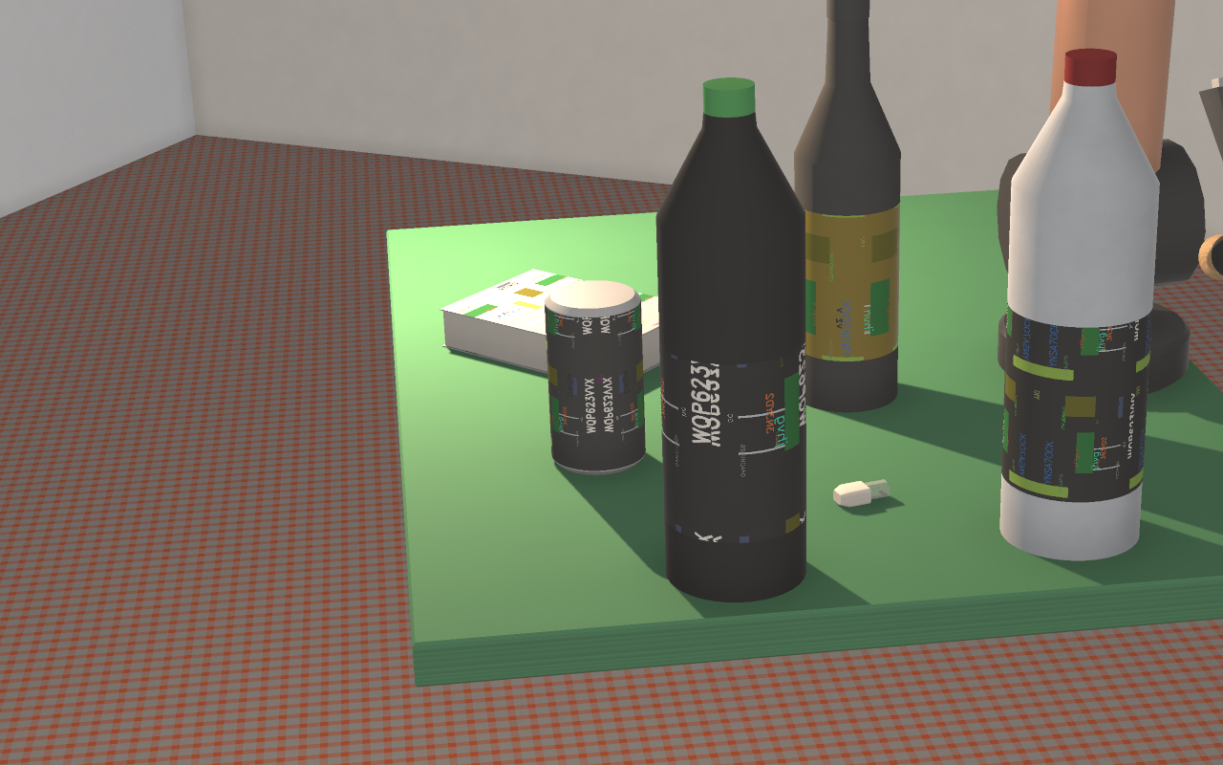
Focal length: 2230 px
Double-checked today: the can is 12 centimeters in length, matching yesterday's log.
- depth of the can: 136 centimeters
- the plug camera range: 133 centimeters
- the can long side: 12 centimeters
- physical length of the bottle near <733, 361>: 28 centimeters
